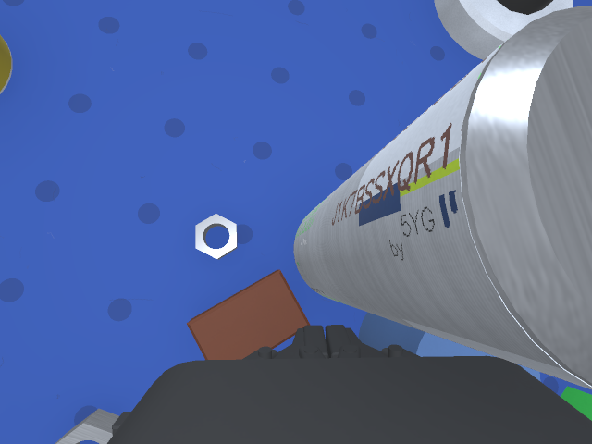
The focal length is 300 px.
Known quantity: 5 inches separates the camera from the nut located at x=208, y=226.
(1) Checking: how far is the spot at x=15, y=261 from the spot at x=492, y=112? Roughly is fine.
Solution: 6 inches
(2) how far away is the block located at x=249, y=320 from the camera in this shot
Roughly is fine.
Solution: 5 inches
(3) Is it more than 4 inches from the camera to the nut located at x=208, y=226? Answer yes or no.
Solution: yes
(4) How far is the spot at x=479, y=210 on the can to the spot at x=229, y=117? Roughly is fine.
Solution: 5 inches
